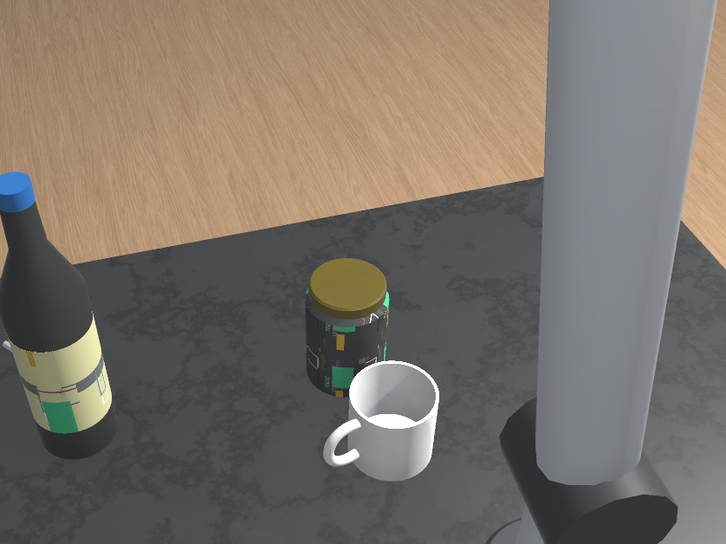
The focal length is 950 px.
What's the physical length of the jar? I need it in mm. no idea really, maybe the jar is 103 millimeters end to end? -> 141 millimeters
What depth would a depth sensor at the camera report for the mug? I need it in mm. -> 945 millimeters
